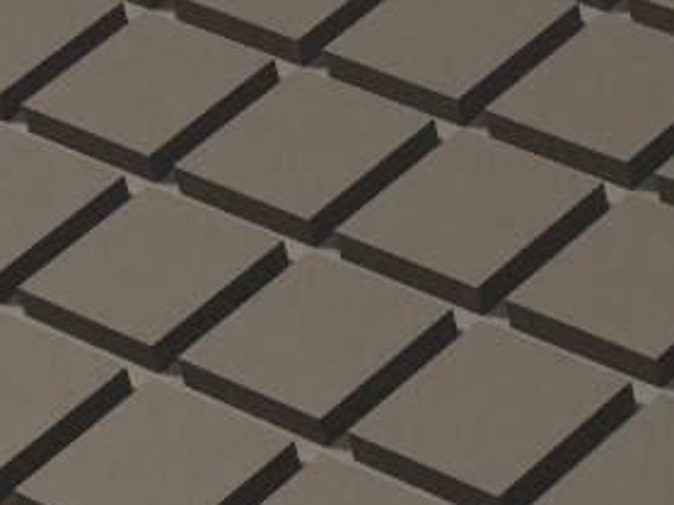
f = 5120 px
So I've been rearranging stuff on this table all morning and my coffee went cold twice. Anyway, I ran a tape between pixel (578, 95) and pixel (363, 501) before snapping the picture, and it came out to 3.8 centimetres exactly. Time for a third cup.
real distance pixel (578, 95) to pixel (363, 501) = 3.8 centimetres.
